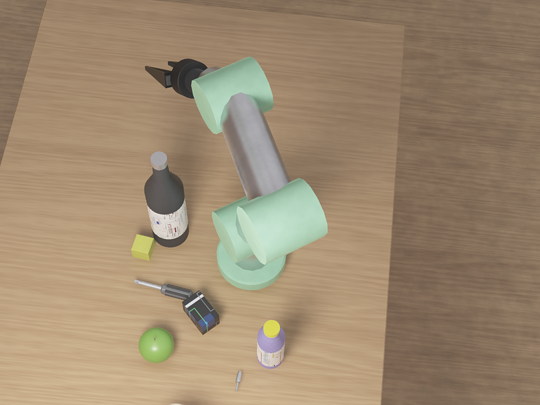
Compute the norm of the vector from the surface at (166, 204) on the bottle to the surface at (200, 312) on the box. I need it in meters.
The surface at (166, 204) on the bottle and the surface at (200, 312) on the box are 0.23 m apart.
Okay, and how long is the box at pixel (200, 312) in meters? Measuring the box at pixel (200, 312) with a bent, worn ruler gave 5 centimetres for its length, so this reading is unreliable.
The true length of the box at pixel (200, 312), not its pixel size, is 0.08 m.
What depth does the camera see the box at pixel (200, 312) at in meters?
The camera is separated from the box at pixel (200, 312) by 1.92 m.
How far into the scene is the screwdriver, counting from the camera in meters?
The camera sees the screwdriver at a depth of 1.96 m.
